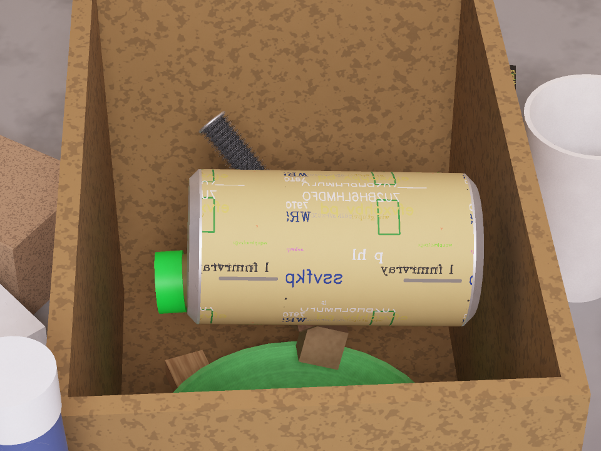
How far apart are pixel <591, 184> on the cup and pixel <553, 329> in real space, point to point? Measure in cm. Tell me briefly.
Close to 27 cm.

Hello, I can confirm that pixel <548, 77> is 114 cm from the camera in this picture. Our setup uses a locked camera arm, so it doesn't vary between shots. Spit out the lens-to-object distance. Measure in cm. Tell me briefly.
114 cm, as you mentioned.

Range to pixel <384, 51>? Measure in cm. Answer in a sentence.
That's 88 cm.

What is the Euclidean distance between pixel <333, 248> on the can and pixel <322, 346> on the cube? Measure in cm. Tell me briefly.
Straight line: 17.2 cm.

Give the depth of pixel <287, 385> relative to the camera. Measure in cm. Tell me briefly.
89.8 cm.

